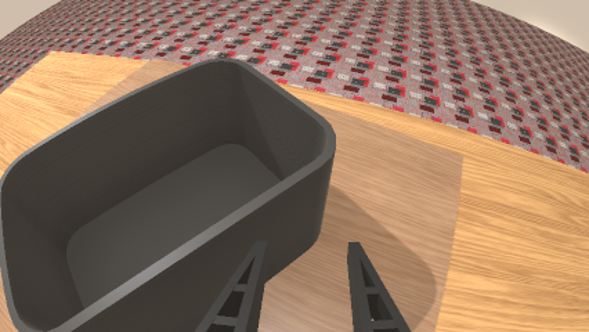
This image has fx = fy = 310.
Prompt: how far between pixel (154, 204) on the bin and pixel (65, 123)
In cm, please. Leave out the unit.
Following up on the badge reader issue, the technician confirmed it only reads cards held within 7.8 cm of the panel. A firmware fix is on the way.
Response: 15.1

